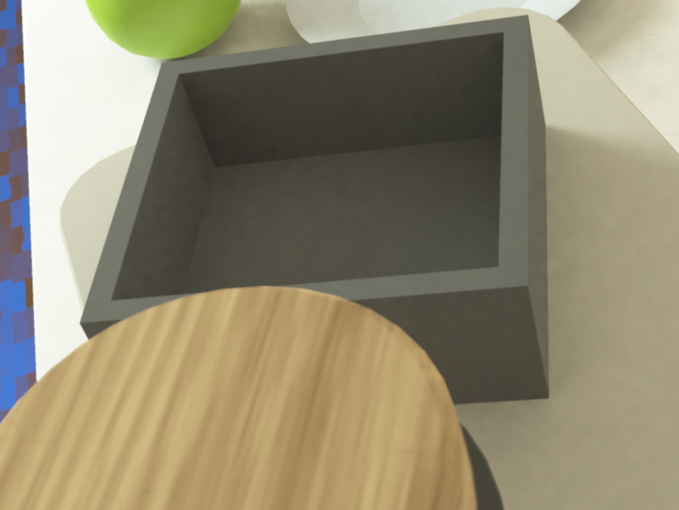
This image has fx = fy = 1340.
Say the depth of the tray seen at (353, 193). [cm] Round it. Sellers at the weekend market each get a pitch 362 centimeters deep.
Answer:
36
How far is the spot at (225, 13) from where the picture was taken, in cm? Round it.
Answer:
69
